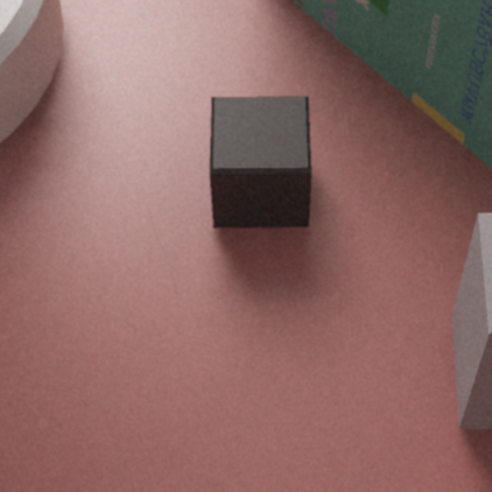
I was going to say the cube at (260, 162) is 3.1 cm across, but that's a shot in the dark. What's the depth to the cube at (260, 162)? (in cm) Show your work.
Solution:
Physical size ≈ 2.7 cm
Edges: (210, 162), (310, 162)
Size in pixels = 310 − 210 = 100 px
Focal length ≈ 1120 px
Distance = focal length × physical size / size in pixels = 1120 × 2.7 / 100 = 30.2 cm
